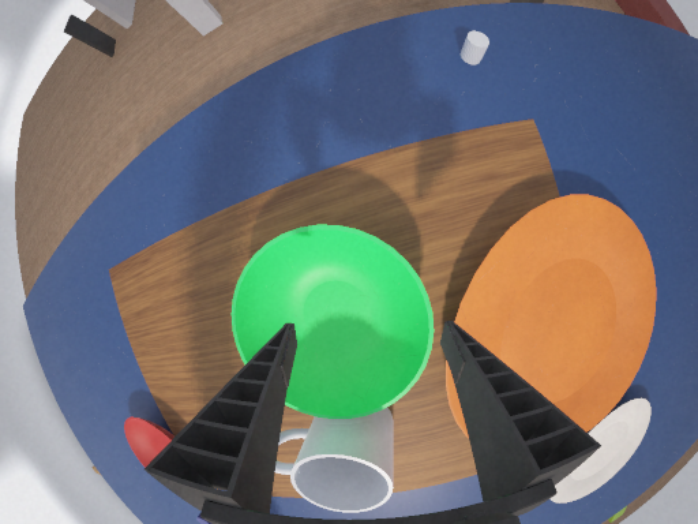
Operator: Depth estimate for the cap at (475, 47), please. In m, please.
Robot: 0.157
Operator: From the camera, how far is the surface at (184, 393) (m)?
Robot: 0.252
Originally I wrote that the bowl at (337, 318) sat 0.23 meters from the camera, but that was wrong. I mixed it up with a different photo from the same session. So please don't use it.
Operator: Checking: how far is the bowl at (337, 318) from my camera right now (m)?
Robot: 0.213
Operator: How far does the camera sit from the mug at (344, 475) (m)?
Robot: 0.189
